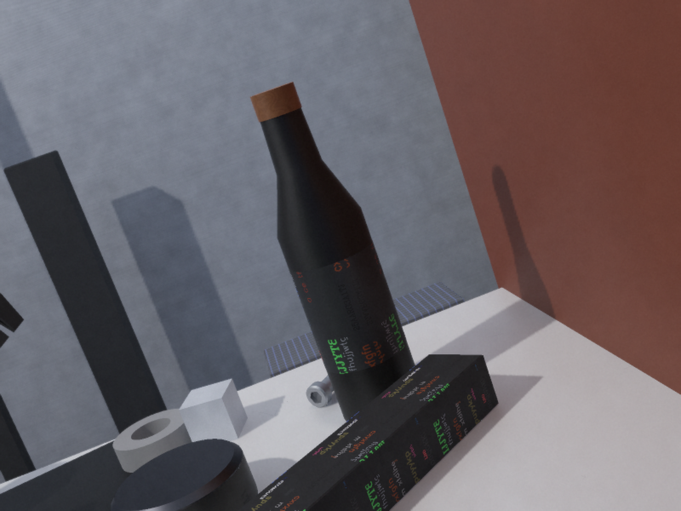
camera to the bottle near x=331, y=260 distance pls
54.3 cm

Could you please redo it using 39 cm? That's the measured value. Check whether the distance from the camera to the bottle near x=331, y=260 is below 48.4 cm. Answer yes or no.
Yes

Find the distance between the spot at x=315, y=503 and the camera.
30.4 cm

